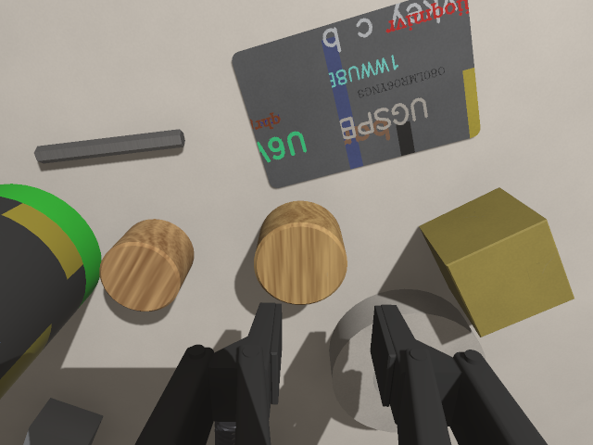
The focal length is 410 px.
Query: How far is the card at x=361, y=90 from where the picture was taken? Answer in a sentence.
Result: I'd estimate 15.4 cm.
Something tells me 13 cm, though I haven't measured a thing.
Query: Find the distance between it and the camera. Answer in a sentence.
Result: The card at x=361, y=90 sits about 15.4 cm away.
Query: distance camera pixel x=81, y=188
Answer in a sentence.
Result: The depth is 17 cm.
